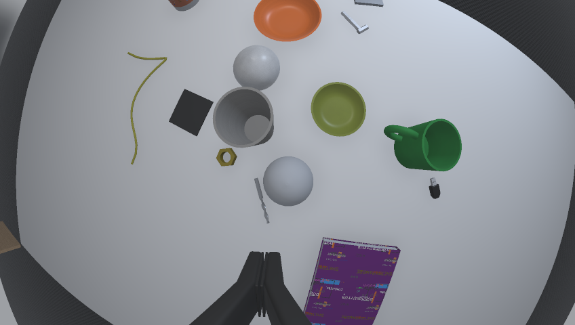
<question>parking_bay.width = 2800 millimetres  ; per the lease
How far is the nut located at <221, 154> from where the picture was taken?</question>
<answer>The z-distance from the camera to the nut located at <221, 154> is 332 millimetres.</answer>
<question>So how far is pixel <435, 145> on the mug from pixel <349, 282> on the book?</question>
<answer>The vector from pixel <435, 145> on the mug to pixel <349, 282> on the book has a length of 251 millimetres.</answer>
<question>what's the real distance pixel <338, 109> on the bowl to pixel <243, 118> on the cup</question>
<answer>The direct distance between pixel <338, 109> on the bowl and pixel <243, 118> on the cup works out to 140 millimetres.</answer>
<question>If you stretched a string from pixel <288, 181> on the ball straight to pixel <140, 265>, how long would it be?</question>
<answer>The direct distance between pixel <288, 181> on the ball and pixel <140, 265> works out to 347 millimetres.</answer>
